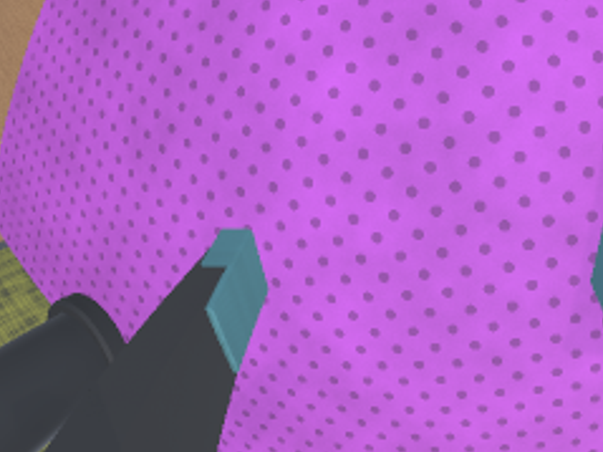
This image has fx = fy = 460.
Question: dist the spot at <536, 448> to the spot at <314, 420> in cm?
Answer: about 13.6 cm

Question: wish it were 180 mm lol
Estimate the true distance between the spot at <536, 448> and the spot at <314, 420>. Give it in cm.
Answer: about 13.6 cm

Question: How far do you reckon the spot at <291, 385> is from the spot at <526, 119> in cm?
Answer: about 20.2 cm

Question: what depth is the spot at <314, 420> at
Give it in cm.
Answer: about 27.4 cm

